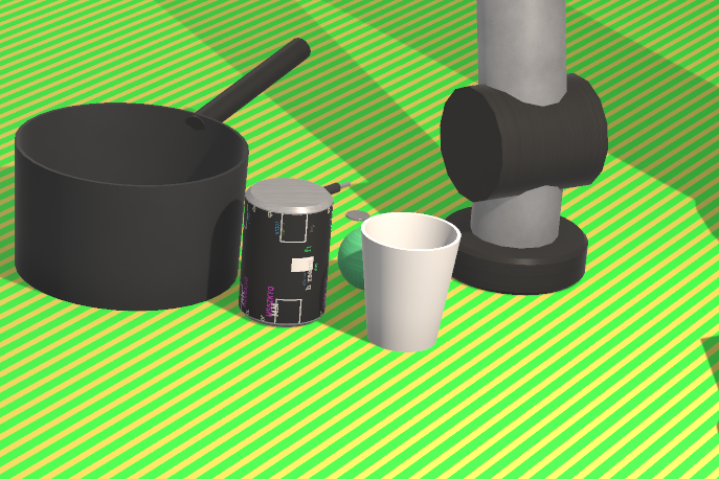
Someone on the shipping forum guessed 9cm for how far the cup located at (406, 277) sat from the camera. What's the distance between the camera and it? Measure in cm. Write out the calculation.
Real span ~ 7.1 cm
Edges: (364, 282), (449, 282)
Span in the image = 449 - 364 = 85 px
Focal length ~ 2940 px
Distance = focal length * real span / span in the image = 2940 * 7.1 / 85 = 245.6 cm
